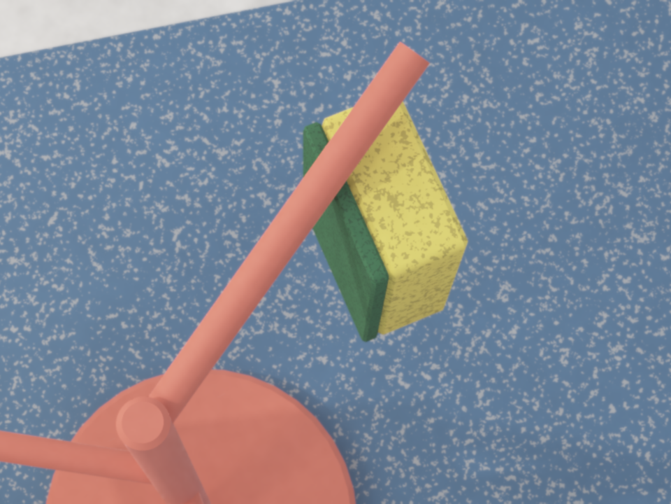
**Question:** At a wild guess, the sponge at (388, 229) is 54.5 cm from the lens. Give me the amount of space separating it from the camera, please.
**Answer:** It's 51.6 cm away.

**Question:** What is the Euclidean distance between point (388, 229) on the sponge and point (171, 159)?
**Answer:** It comes to 36.6 cm.

